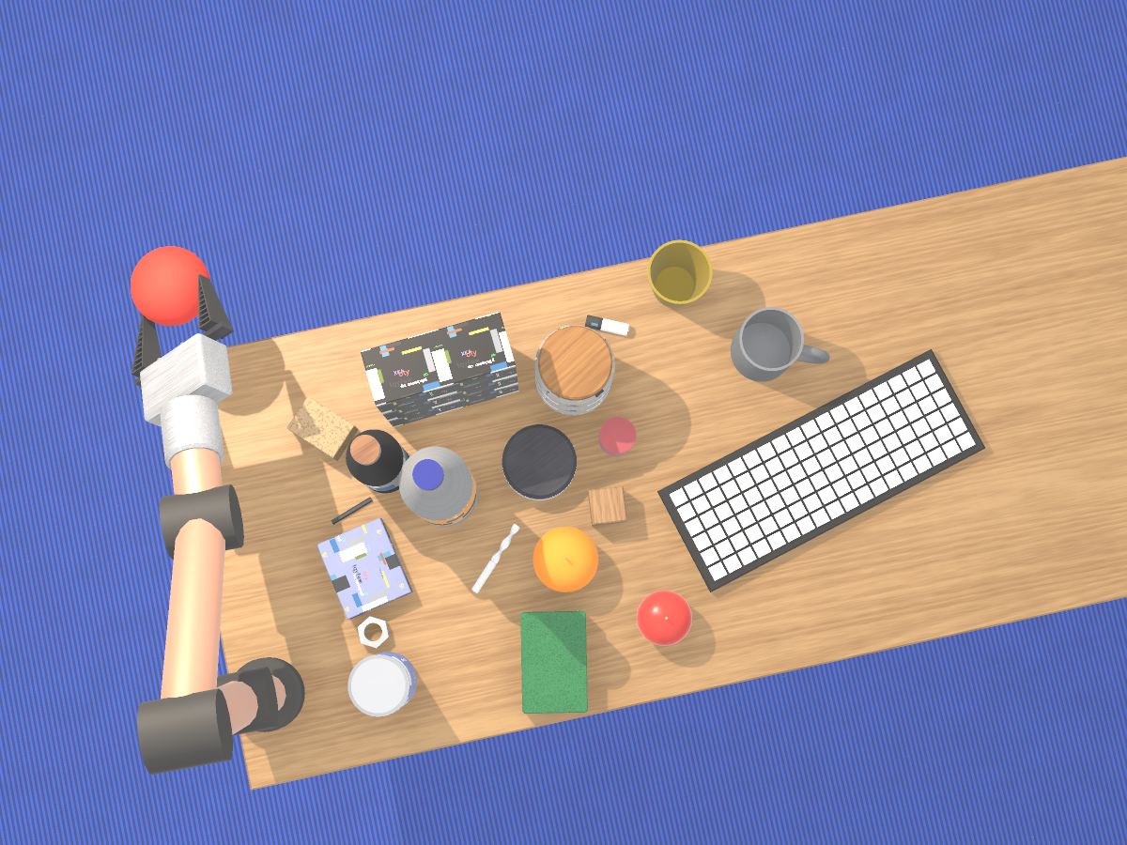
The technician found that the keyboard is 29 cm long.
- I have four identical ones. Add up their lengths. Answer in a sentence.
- It works out to 116 cm.
